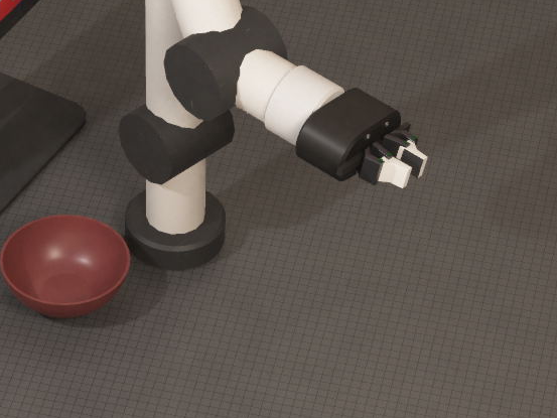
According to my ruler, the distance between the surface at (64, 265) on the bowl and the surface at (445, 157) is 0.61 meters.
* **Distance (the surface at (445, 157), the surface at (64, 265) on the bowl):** 0.61 meters
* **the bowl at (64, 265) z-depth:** 4.16 meters
